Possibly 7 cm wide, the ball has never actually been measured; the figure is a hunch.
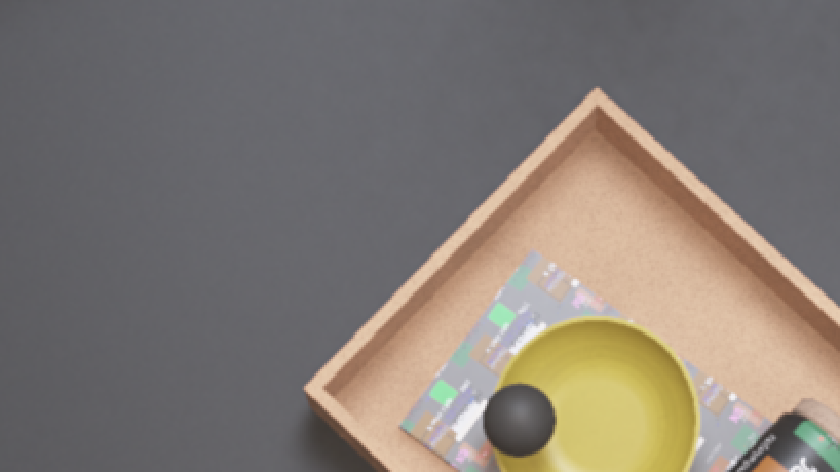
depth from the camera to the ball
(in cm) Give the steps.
True span ≈ 5.0 cm
Edges: (483, 420), (555, 420)
Apparent span = 555 − 483 = 72 px
Focal length ≈ 3560 px
Distance from the camera = focal length × true span ÷ apparent span = 3560 × 5.0 ÷ 72 = 247.2 cm
